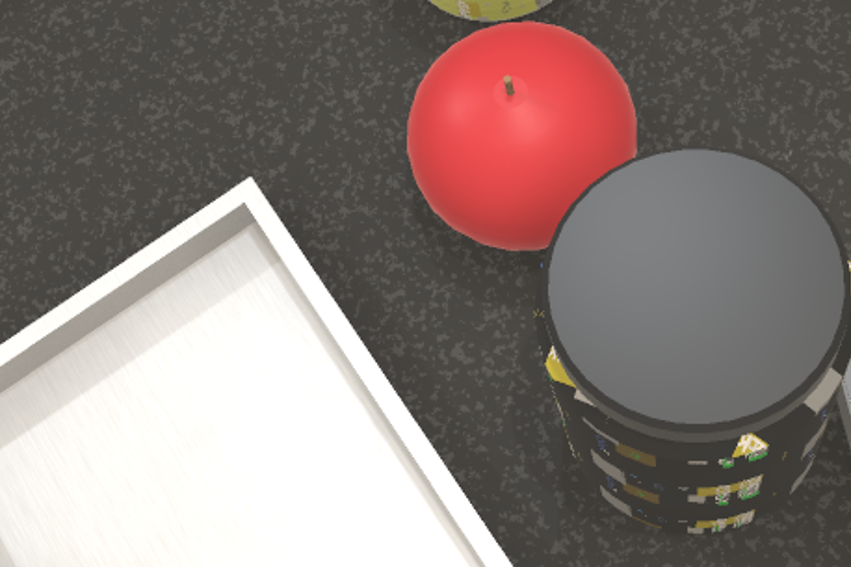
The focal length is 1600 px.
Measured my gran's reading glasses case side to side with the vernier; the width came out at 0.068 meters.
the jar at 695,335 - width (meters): 0.085
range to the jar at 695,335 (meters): 0.419
